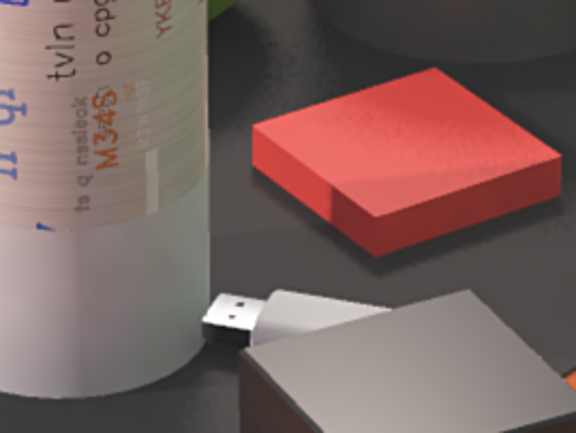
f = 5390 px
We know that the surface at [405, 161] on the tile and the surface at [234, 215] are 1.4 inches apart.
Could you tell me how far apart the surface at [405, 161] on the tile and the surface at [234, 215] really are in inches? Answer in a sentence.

The segment joining the surface at [405, 161] on the tile and the surface at [234, 215] has a length of 1.4 inches.

